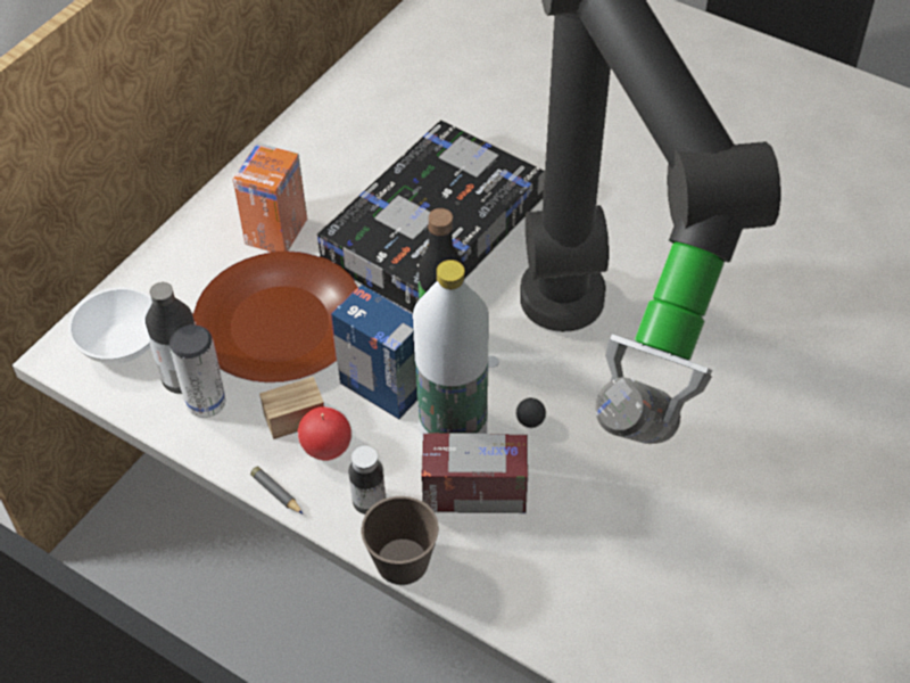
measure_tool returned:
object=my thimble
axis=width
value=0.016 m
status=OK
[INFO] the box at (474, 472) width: 0.13 m
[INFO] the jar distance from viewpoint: 1.41 m
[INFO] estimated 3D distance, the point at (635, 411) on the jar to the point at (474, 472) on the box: 0.31 m
